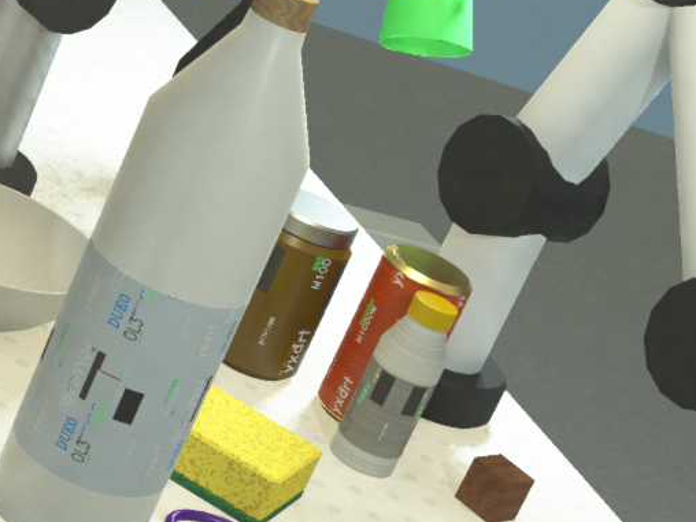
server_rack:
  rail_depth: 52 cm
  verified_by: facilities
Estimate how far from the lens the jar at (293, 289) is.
about 124.6 cm
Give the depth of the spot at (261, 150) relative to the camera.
about 89.6 cm
